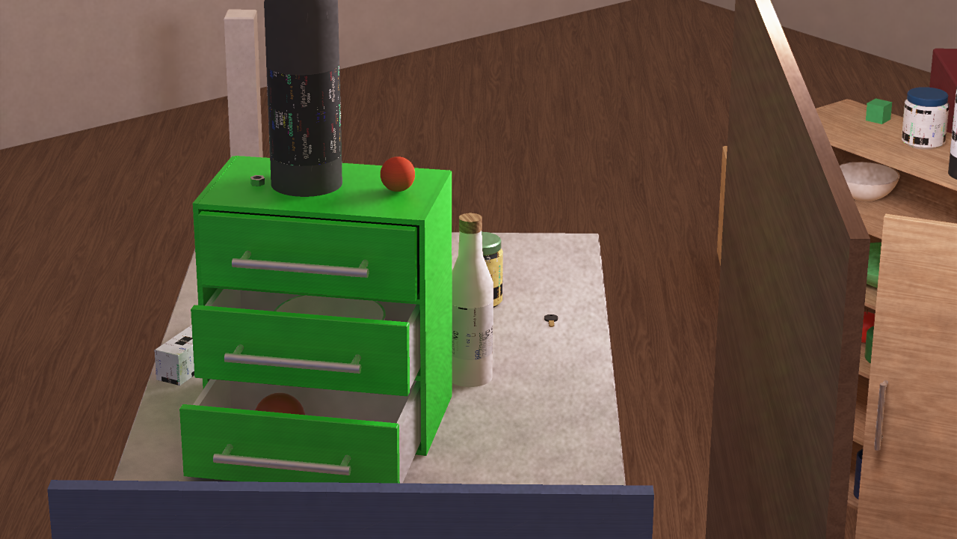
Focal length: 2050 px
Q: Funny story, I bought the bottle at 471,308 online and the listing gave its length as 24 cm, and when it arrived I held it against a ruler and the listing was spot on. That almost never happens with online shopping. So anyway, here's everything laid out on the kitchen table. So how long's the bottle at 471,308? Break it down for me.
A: Actual size ≈ 24.0 cm (from the question)
So the length is 24.0 cm.
